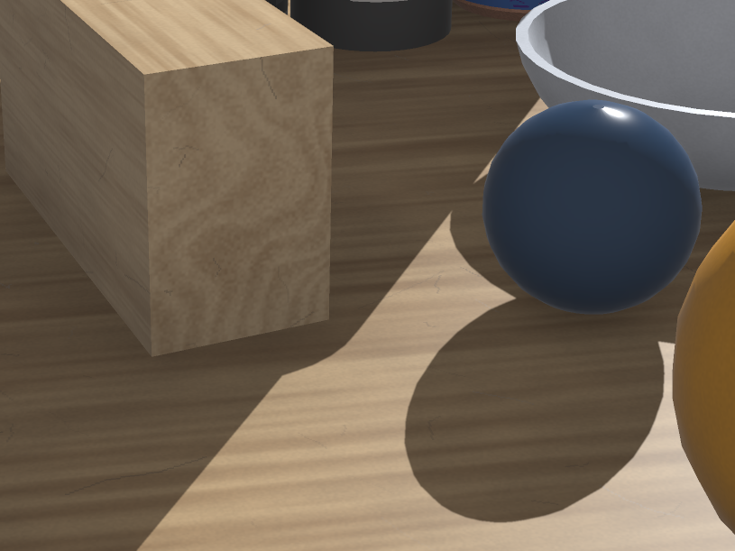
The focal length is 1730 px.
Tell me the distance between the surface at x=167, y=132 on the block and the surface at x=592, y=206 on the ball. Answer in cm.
approx. 8.1 cm

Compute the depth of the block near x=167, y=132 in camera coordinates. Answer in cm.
approx. 32 cm

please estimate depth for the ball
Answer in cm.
approx. 32.5 cm

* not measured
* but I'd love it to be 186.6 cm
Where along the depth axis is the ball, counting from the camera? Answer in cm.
approx. 32.5 cm

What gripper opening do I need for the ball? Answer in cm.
approx. 4.2 cm

